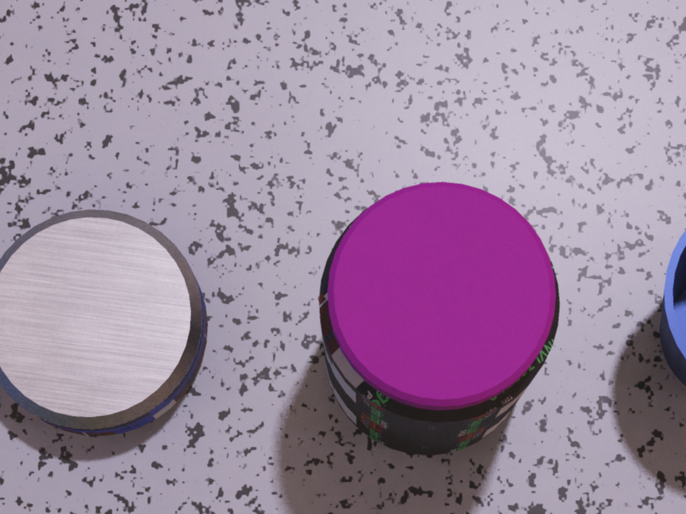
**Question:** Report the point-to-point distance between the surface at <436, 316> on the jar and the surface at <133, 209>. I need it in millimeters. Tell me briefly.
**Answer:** Looks like 197 millimetres.

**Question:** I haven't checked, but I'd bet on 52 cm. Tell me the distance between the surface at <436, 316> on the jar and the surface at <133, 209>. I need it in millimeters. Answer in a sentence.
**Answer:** They're about 197 millimetres apart.

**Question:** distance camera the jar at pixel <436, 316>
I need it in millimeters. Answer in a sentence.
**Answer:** The depth is 597 millimetres.

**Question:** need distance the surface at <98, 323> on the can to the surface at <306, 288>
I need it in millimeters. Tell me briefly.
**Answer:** Estimated: 88 millimetres.

